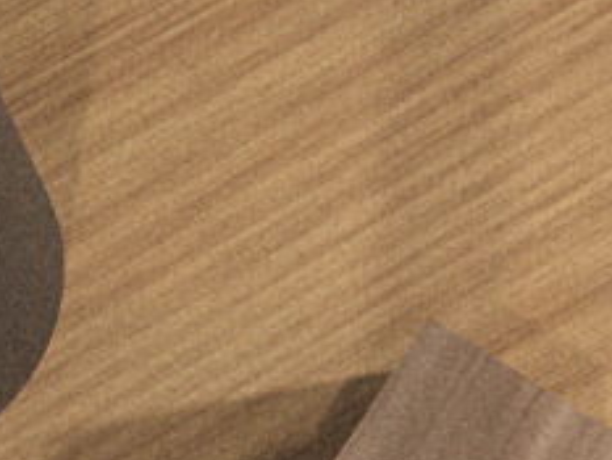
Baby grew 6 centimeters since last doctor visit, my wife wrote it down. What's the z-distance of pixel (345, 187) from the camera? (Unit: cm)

18.1 cm

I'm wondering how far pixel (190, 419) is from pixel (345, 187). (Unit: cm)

4 cm

